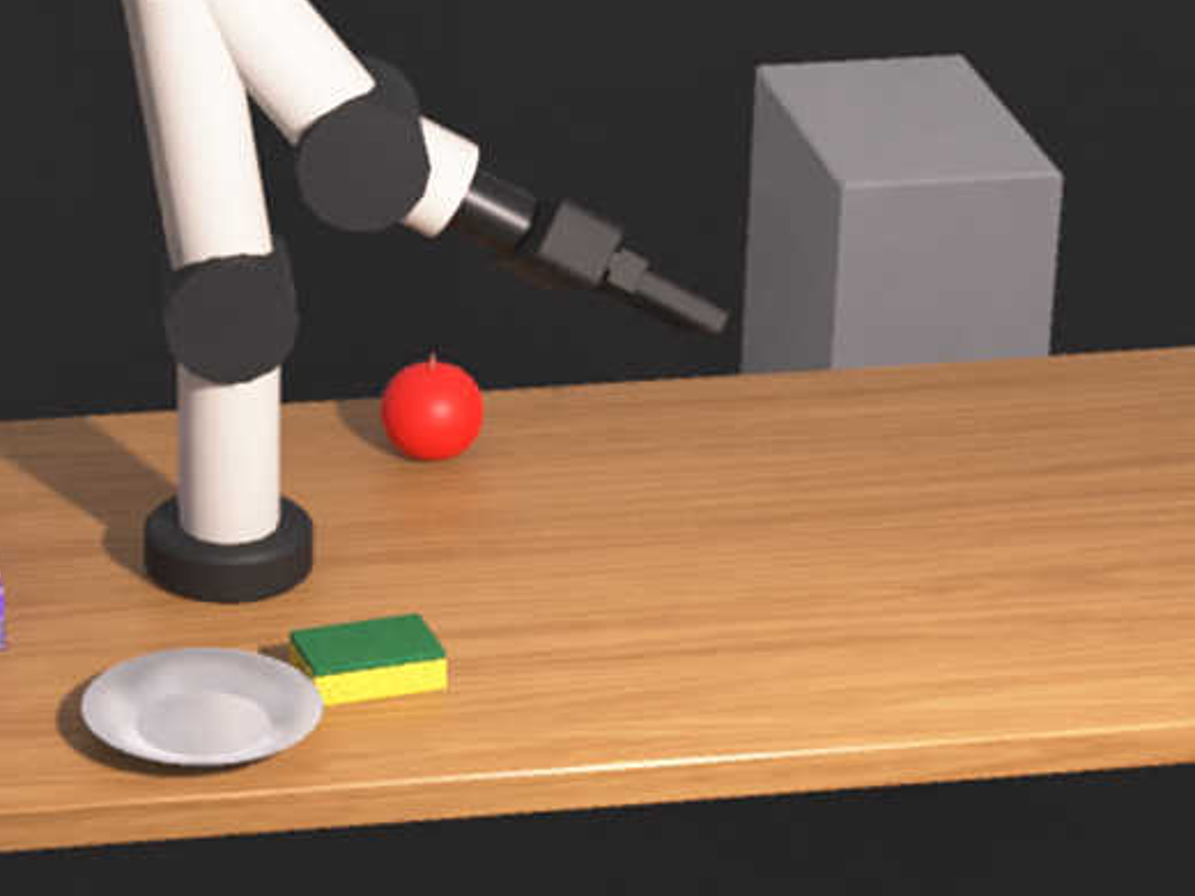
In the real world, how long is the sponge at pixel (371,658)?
0.3 ft
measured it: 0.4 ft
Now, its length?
0.4 ft
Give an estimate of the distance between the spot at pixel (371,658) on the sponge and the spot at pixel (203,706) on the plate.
0.5 ft
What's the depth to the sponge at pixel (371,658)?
12.1 ft
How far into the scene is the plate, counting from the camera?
12 ft
